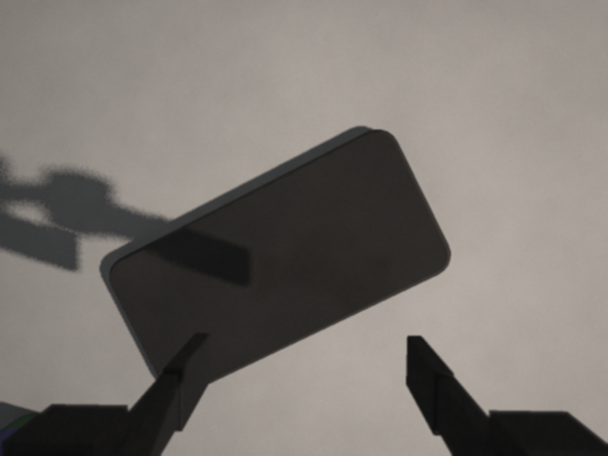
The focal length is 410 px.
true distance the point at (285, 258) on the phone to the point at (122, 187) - 9.2 cm
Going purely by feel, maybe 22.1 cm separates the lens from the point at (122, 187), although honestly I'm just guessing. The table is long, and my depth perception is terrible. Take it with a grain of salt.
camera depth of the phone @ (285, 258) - 19.9 cm
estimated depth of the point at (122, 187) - 21 cm
